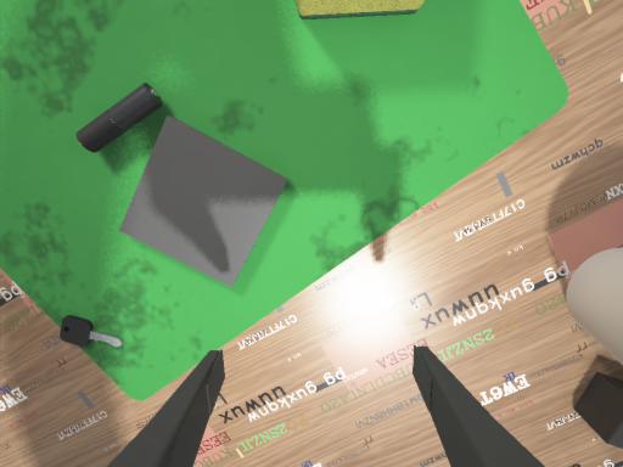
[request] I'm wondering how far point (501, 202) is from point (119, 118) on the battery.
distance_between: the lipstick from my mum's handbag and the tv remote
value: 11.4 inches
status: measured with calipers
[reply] 9 inches.
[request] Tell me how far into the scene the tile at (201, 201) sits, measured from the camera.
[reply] 8.5 inches.
